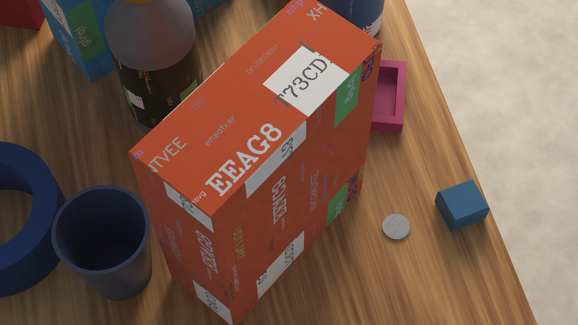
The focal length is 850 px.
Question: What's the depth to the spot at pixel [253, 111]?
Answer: 0.501 meters or so.

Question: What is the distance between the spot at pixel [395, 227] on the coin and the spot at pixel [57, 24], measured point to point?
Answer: Estimated: 0.33 meters.

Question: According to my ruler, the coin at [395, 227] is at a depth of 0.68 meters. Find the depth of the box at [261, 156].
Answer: That's 0.487 meters.

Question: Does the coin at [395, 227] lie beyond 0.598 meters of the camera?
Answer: Yes

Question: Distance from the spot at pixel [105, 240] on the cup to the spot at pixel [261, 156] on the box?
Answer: It comes to 0.224 meters.

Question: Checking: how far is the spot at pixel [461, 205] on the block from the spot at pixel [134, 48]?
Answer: 0.277 meters

